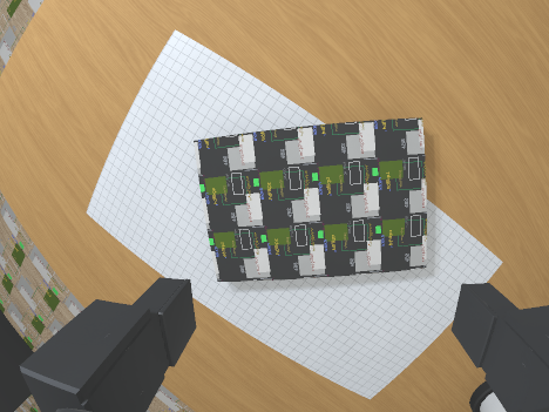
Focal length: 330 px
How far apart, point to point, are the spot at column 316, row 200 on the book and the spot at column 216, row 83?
16.9 cm.
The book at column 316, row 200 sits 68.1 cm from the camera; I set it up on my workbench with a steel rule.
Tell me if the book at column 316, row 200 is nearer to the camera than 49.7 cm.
No.
